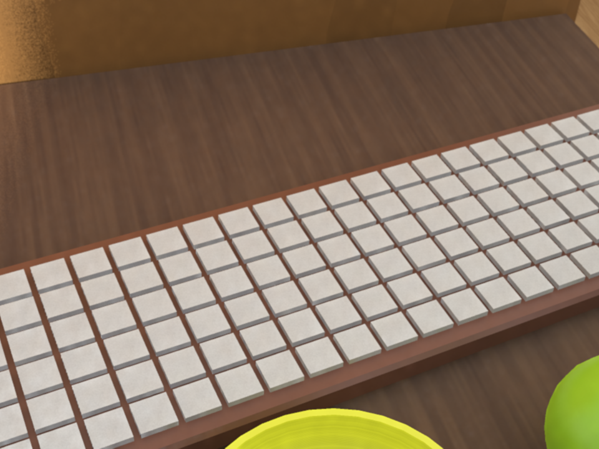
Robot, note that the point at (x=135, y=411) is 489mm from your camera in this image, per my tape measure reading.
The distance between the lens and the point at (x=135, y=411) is 489mm.
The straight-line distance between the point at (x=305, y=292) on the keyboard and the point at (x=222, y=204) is 115mm.
